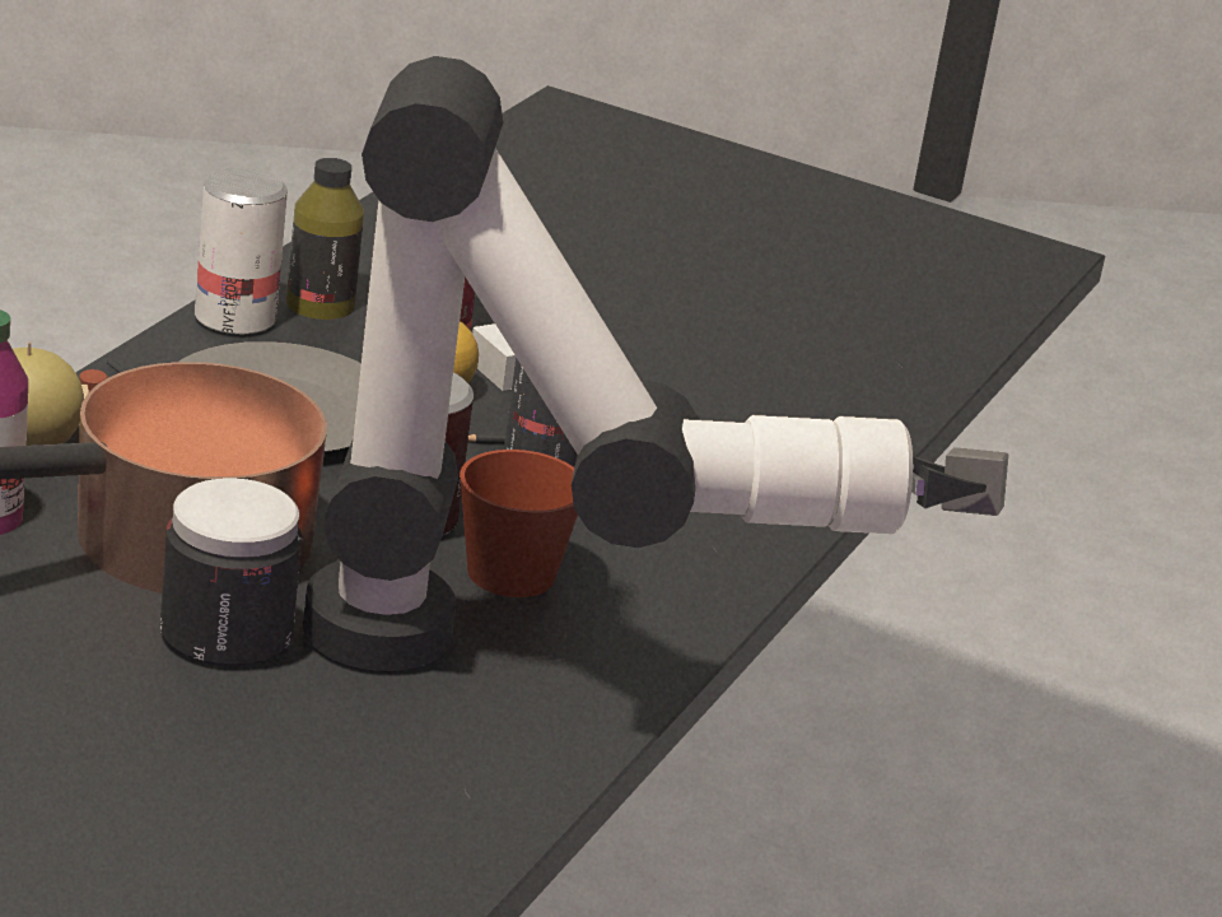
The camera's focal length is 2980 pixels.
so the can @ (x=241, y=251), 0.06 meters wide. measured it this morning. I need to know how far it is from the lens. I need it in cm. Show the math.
Real span ≈ 6.0 cm (your figure)
Edge pixels: (199, 248), (282, 255)
Span in the image = √((282 - 199)² + (255 - 248)²) = 83 px
Depth = focal length × real span / span in the image = 2980 × 6.0 / 83 = 215.4 cm
